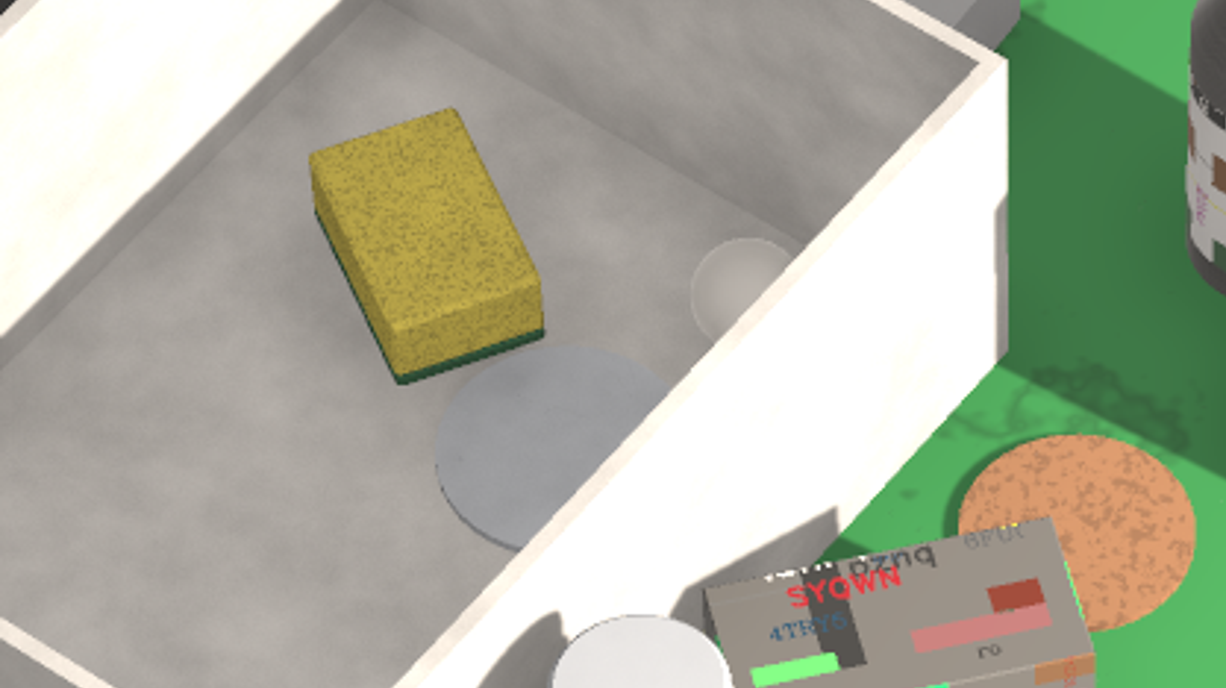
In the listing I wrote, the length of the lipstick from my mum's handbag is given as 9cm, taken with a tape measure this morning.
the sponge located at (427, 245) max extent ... 10cm
